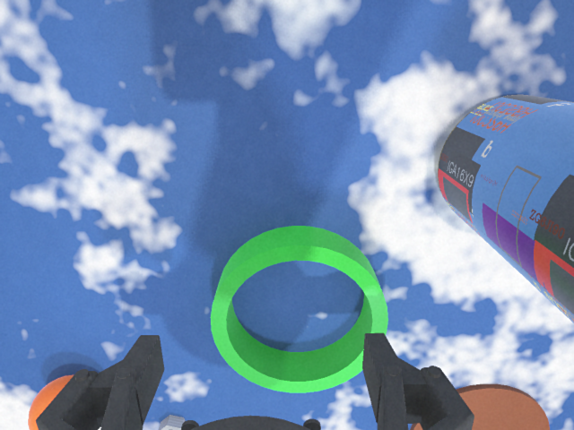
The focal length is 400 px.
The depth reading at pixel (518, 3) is 18 cm.
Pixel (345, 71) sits 19 cm from the camera.
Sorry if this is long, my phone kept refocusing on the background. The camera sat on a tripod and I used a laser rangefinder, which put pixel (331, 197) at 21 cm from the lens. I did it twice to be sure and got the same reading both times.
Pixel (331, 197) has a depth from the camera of 21 cm.
